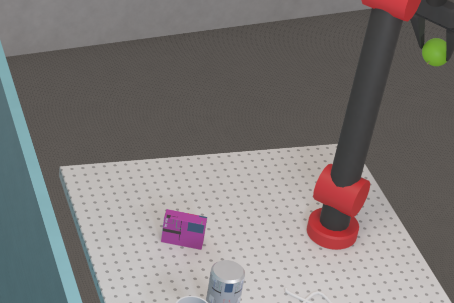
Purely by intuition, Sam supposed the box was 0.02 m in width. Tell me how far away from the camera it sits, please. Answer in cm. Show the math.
Real span ≈ 8.7 cm
Opposite edges: (163, 225), (204, 233)
Apparent span = √((204 − 163)² + (233 − 225)²) = 42 px
Focal length ≈ 1270 px
Distance from the camera = focal length × real span / apparent span = 1270 × 8.7 / 42 = 263.1 cm
